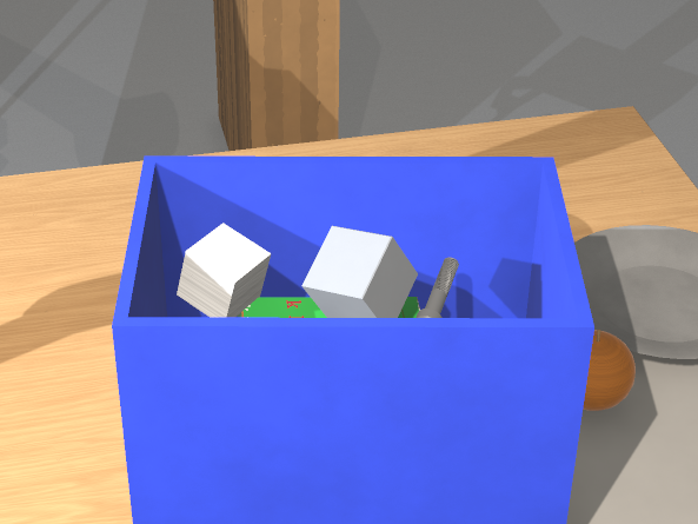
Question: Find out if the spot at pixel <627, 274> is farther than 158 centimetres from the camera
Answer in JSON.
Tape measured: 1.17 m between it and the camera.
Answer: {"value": false}

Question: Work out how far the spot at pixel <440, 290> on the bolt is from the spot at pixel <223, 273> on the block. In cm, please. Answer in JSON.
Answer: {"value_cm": 14.4}

